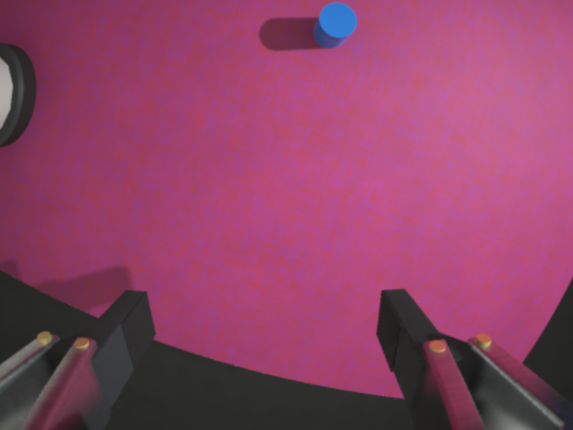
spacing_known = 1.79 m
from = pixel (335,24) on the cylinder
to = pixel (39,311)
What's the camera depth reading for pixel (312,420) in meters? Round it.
The camera is 1.54 m from pixel (312,420).

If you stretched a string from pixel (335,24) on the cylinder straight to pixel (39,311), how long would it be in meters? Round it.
From what you told me, 1.79 m.

